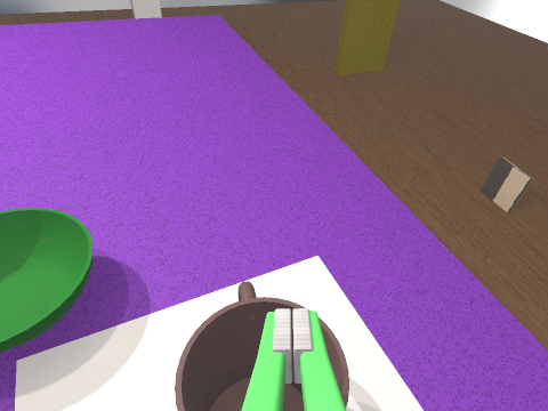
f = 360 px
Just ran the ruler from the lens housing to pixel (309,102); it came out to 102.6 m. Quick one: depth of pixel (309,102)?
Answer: That 102.6 m doesn't fit this picture. I'd estimate 102.6 inches.
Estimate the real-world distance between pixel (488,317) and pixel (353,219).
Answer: ~6.5 inches.
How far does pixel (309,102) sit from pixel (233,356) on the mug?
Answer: ~99.3 inches.
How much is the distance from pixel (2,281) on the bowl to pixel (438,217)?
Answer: ~70.3 inches.
